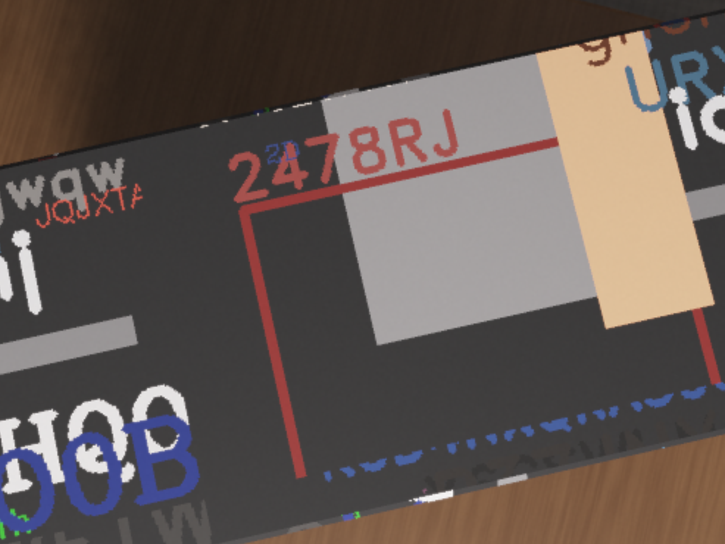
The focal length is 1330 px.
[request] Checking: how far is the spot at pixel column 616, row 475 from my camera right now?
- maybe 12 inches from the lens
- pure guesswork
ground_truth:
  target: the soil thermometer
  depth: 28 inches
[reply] 15.4 inches.
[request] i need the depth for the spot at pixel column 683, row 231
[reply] 7.4 inches.
